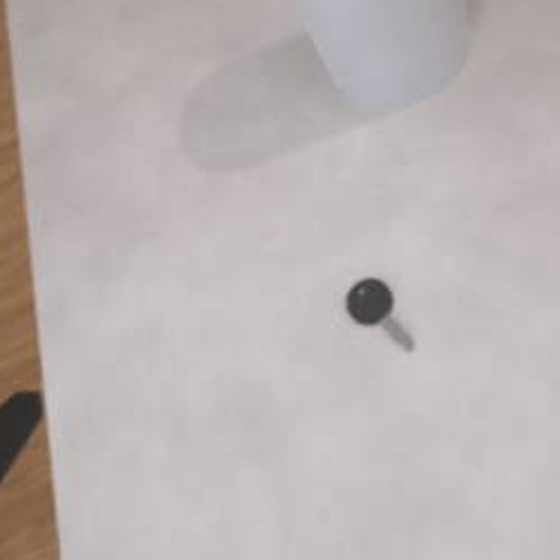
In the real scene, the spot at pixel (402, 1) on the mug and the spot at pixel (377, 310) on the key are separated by 15 centimeters, point to point.
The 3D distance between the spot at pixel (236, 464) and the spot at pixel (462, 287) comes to 14 centimeters.
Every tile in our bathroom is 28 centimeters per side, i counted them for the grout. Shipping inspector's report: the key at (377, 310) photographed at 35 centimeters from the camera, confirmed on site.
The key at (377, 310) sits 35 centimeters from the camera.
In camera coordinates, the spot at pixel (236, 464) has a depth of 36 centimeters.
